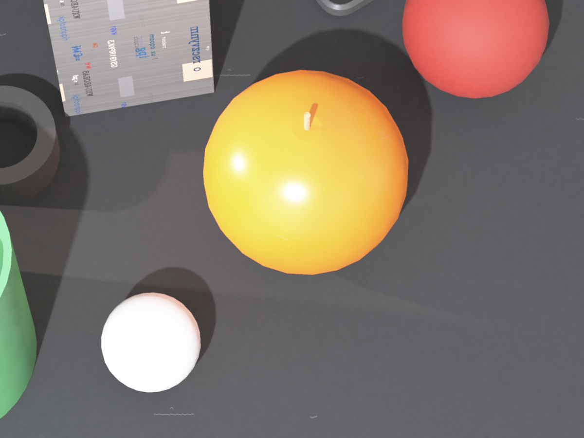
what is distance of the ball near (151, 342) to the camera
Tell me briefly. Roughly 83.1 centimetres from the viewpoint.
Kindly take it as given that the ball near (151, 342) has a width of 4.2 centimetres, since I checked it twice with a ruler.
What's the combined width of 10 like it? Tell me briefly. That comes to 42 centimetres.
